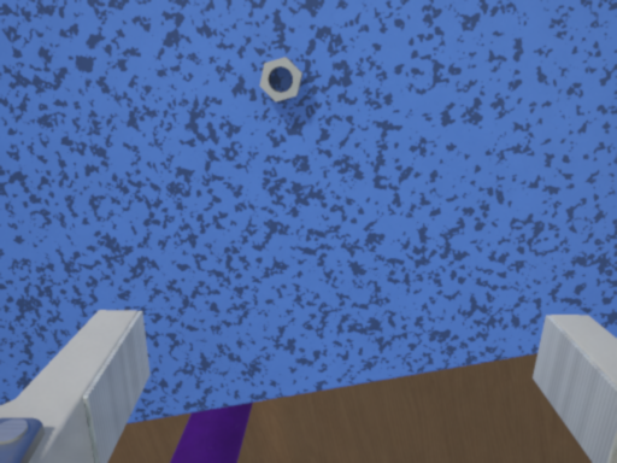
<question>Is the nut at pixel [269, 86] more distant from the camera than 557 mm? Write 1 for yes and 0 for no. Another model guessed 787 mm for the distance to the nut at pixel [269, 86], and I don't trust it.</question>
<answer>0.</answer>
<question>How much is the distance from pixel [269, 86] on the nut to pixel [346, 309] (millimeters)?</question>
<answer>91 mm.</answer>
